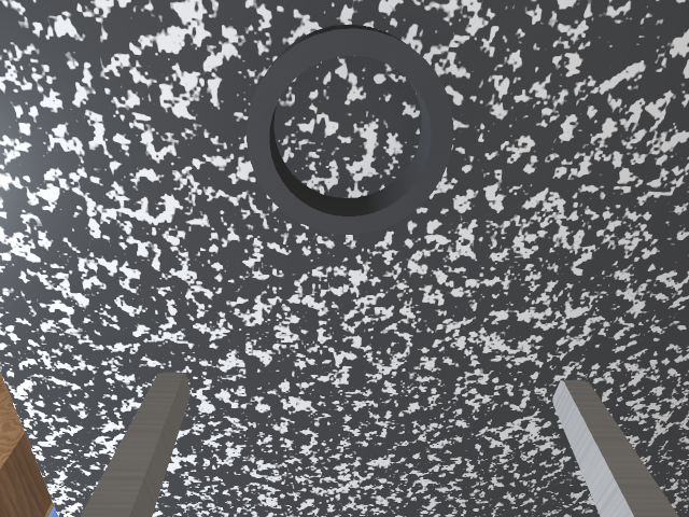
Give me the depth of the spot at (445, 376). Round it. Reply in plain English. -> It's roughly 33 cm from the lens.
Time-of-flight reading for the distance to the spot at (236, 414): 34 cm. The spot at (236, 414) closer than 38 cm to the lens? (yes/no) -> yes
